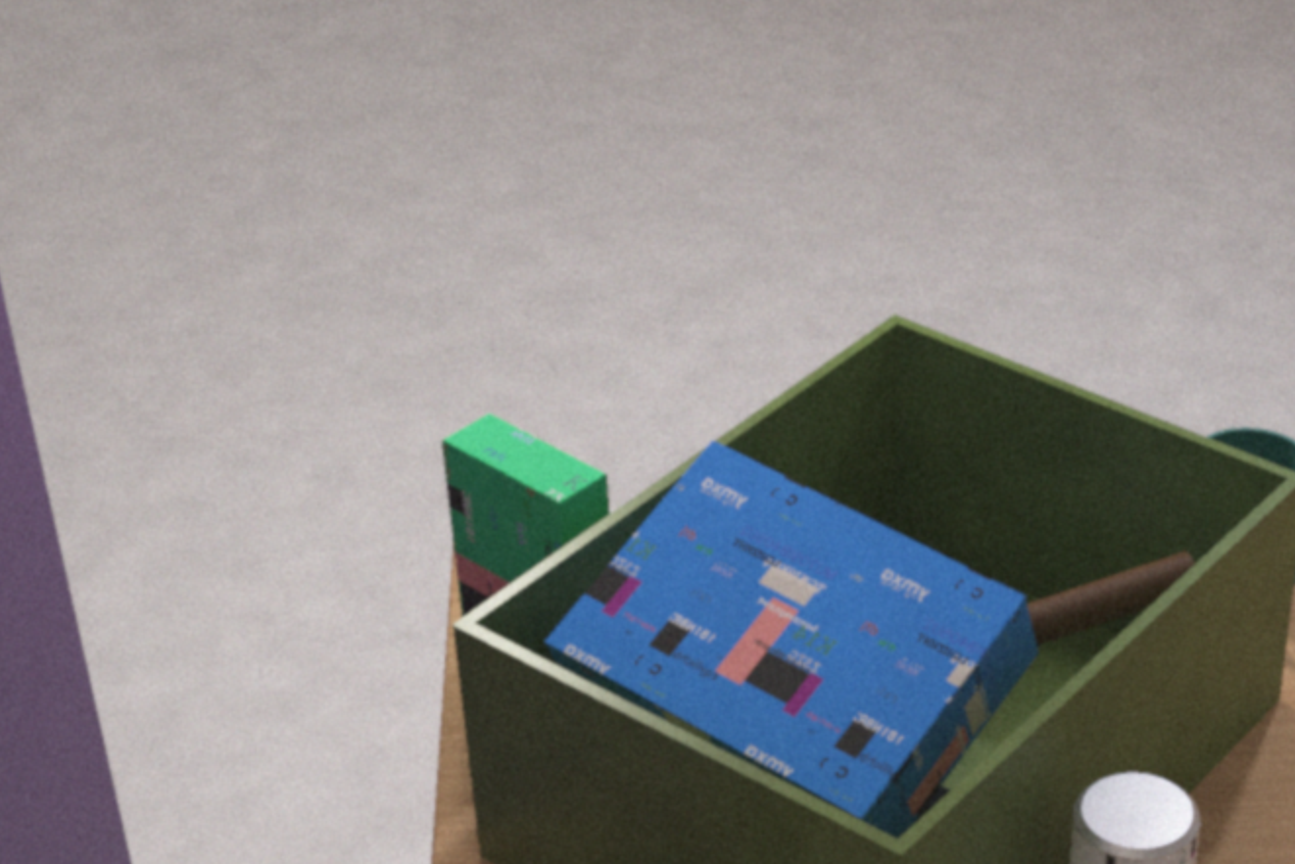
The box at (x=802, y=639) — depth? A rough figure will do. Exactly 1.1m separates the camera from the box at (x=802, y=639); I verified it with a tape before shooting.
1.1m
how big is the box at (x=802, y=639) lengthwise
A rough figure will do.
0.2m
